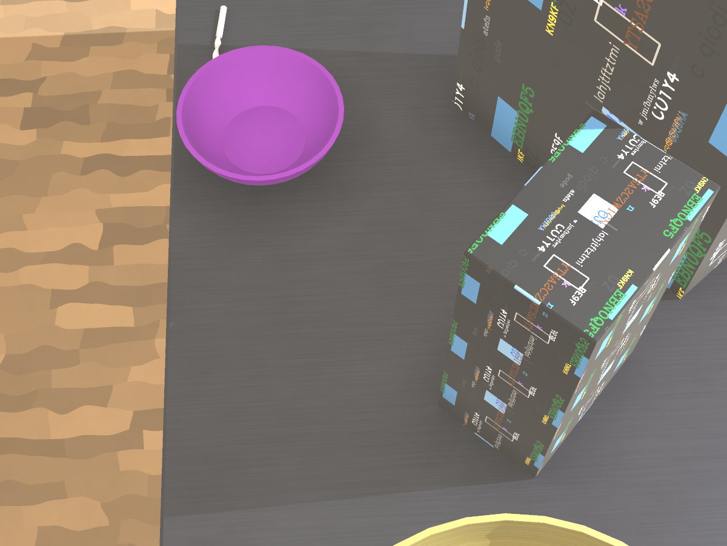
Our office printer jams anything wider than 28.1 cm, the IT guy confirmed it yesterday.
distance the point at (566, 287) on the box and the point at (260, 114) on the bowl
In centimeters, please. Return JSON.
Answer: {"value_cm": 29.4}
